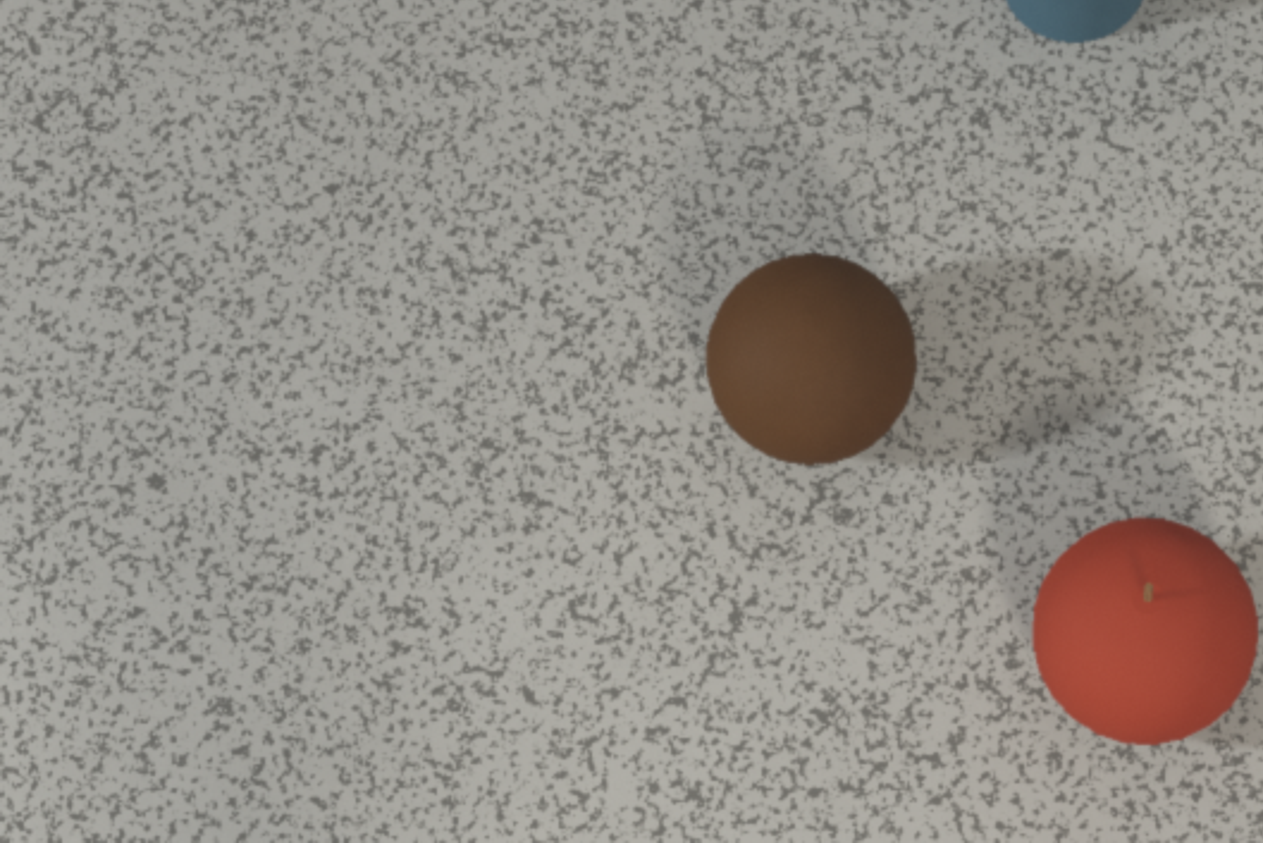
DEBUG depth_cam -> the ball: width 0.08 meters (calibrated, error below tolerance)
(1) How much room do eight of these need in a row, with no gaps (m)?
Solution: 0.64 meters
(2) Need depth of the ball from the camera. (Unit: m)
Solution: 1.51 meters
